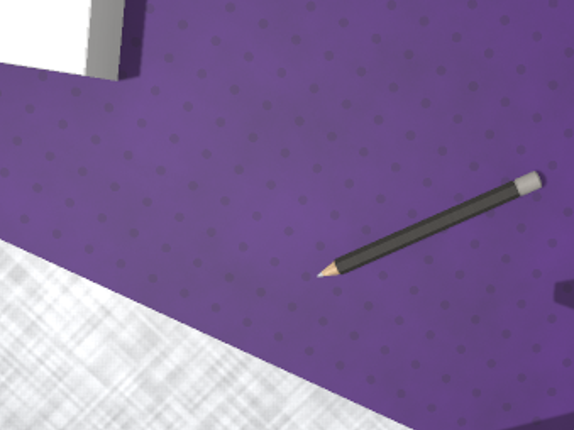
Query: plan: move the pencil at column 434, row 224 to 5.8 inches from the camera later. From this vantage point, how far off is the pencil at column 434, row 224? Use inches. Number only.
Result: 14.4
